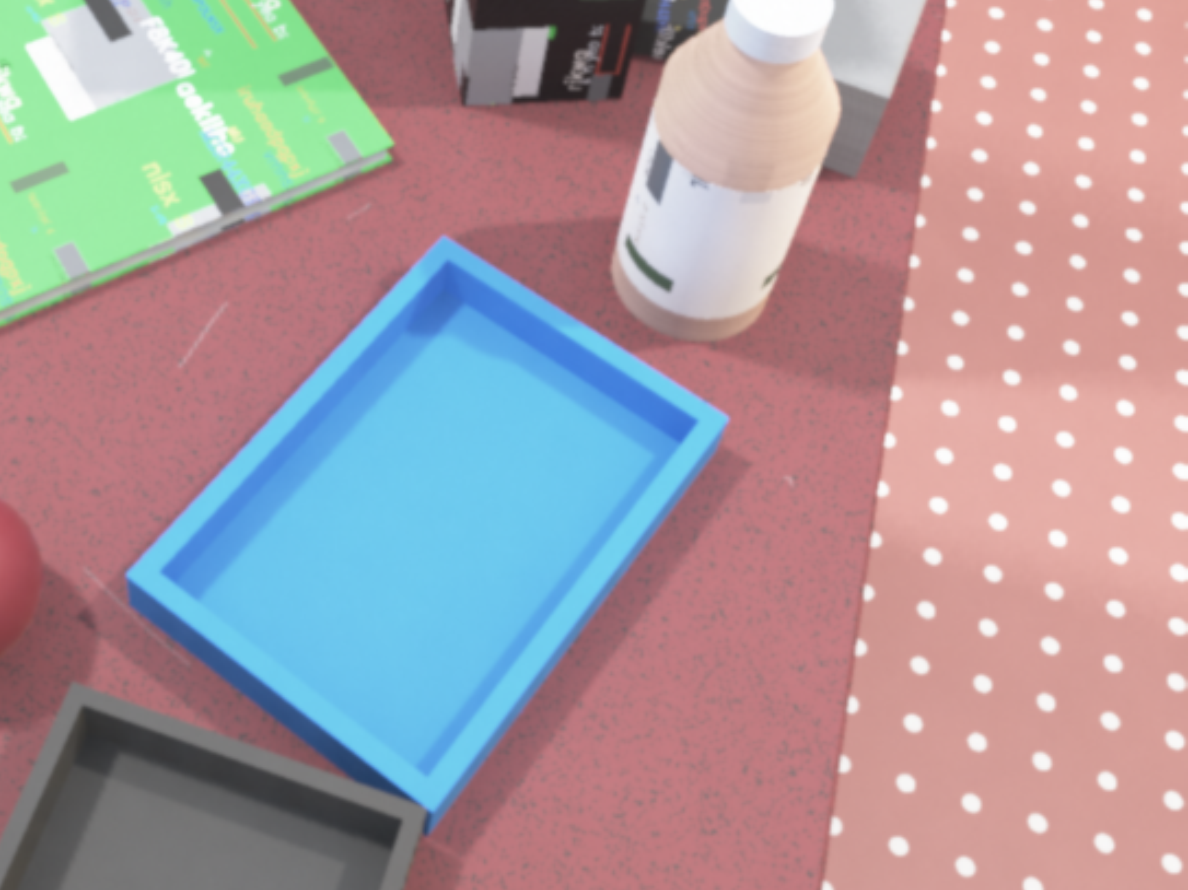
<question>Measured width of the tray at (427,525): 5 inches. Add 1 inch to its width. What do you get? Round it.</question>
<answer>6 inches</answer>
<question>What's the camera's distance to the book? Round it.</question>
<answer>29 inches</answer>
